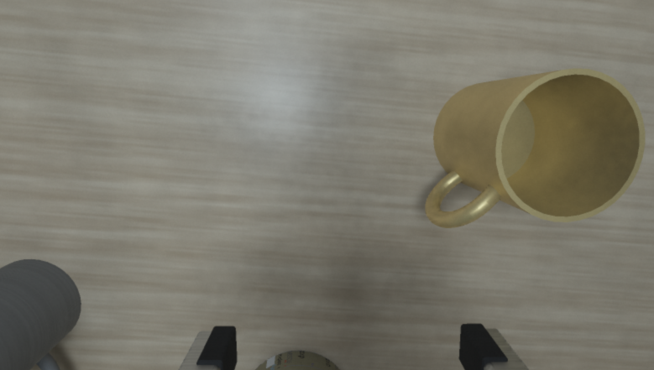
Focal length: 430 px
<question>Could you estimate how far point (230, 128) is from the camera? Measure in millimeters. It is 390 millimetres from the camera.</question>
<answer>390 millimetres</answer>
